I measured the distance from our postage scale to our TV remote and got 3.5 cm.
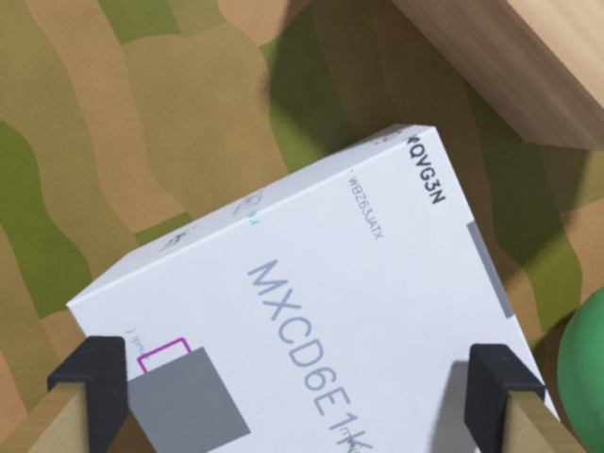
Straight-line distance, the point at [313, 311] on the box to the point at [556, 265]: 9.6 cm.
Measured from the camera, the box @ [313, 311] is 12.8 cm away.
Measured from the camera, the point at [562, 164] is 17.1 cm away.
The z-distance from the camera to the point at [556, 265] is 17.8 cm.
